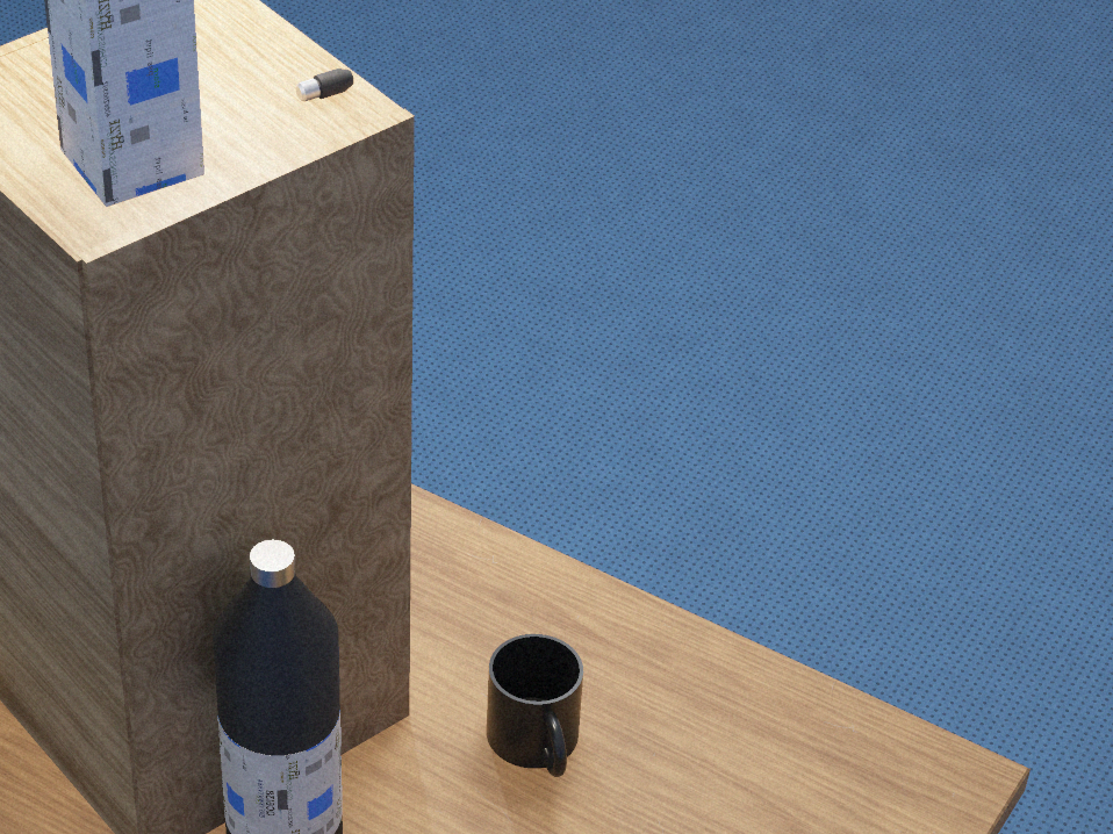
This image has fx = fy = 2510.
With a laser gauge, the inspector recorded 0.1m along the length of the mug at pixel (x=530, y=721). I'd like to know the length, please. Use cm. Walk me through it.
Physical size ≈ 10.0 cm (as stated)
Answer: 10.0 cm
